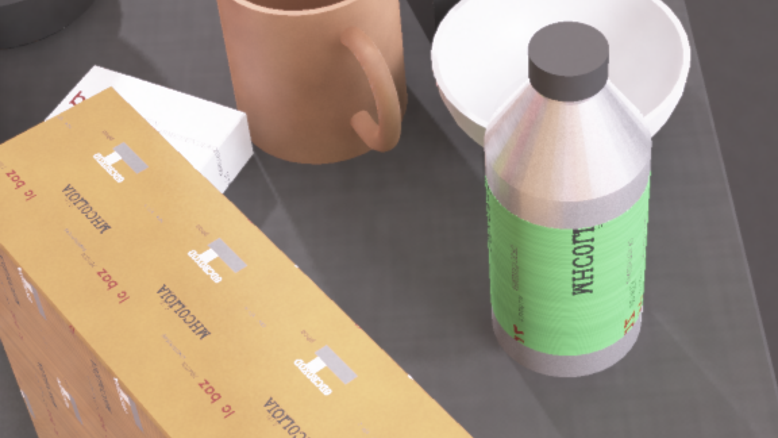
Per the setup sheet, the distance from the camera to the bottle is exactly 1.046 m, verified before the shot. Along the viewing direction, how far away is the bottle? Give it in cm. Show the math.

Depth = 104.6 cm (your figure)
Answer: 104.6 cm
